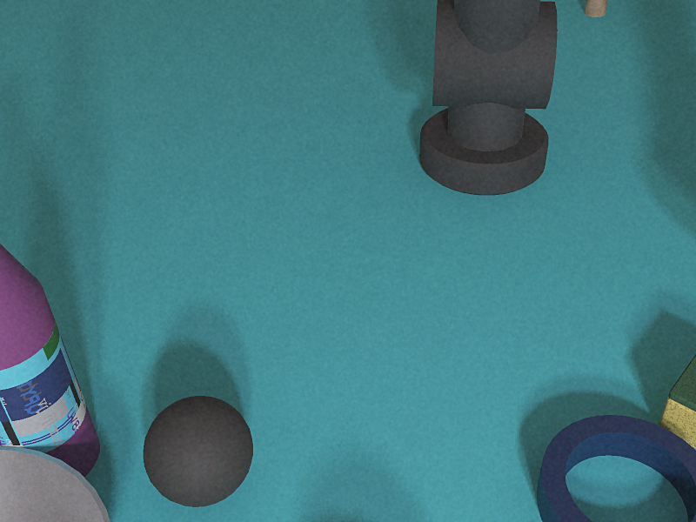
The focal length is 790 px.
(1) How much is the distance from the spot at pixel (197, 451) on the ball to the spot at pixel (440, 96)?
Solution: Straight line: 394 millimeters.
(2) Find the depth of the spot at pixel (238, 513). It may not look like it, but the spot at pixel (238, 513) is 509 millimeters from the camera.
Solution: 509 millimeters, going by the figure you gave.
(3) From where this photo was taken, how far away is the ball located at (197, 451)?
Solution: It's 472 millimeters away.
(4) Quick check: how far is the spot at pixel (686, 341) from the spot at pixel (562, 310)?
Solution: I get 97 millimeters.
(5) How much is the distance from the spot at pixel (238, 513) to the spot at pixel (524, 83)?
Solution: I get 445 millimeters.
